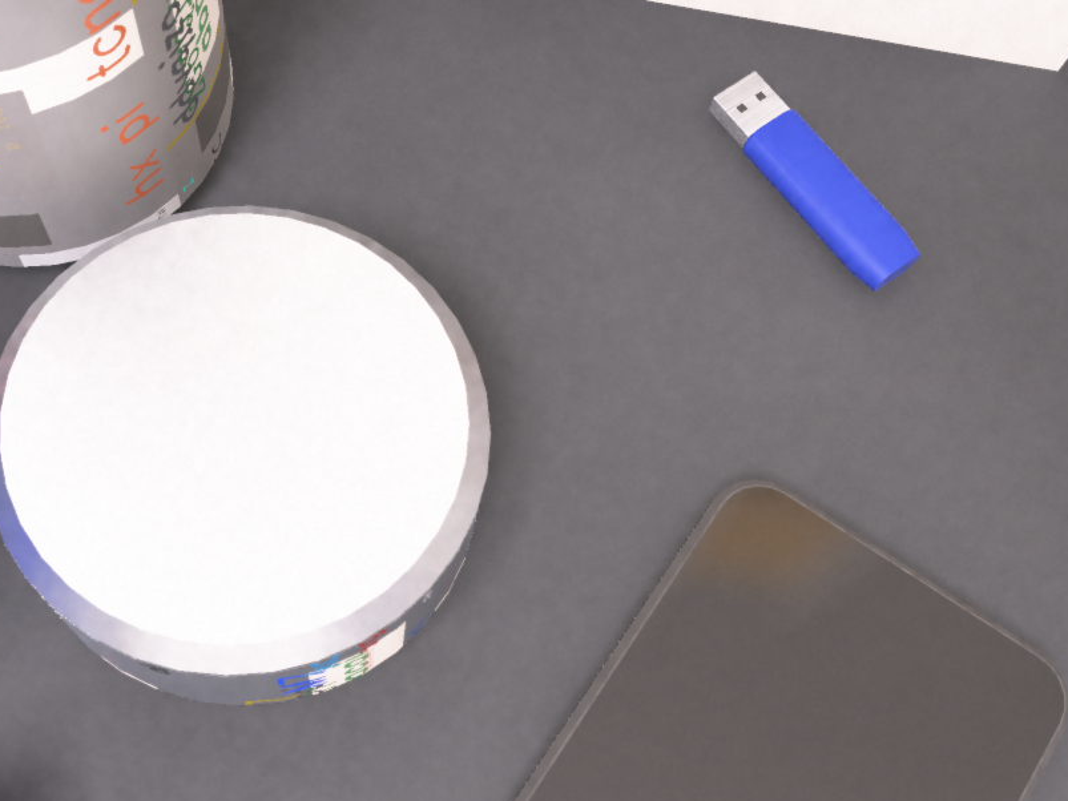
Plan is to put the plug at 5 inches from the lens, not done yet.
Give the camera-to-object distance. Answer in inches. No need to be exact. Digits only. 11
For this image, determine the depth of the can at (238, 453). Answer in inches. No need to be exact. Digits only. 9
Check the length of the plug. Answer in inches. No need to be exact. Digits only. 2
